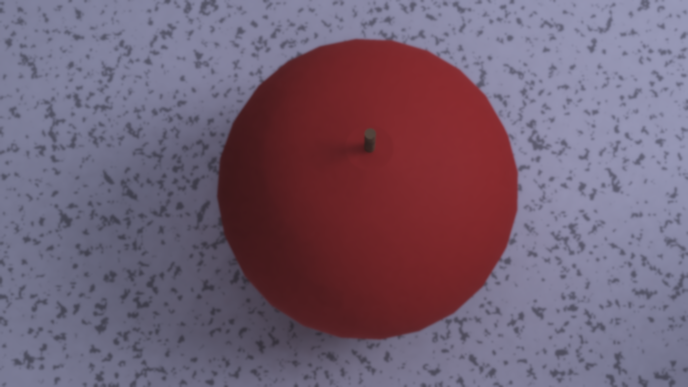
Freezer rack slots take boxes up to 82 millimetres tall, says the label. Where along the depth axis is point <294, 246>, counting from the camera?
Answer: ~286 millimetres
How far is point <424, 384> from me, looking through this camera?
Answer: ~338 millimetres
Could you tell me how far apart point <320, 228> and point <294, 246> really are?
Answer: ~8 millimetres
